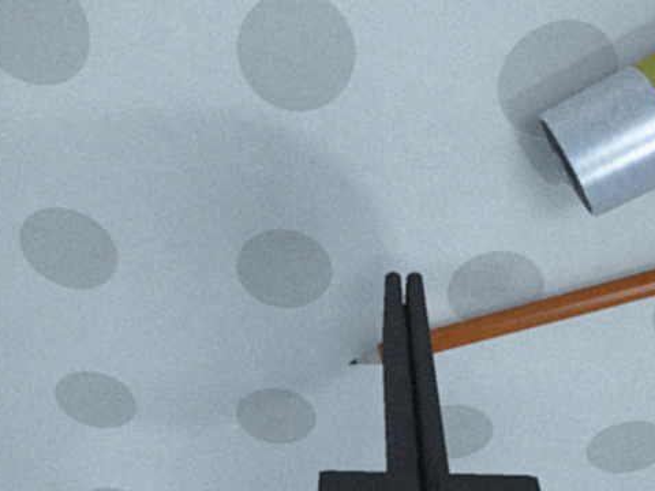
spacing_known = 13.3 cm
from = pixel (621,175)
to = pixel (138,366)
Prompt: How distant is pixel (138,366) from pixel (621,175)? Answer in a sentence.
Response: Going straight from pixel (621,175) to pixel (138,366) covers 13.3 cm.

